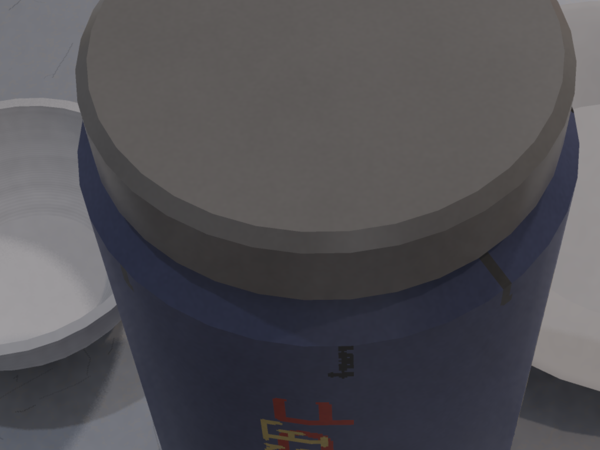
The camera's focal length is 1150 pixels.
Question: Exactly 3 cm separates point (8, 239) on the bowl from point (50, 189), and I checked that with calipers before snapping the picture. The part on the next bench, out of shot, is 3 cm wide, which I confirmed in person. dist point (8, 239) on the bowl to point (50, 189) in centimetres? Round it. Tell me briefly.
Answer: The stated value is 3 cm.

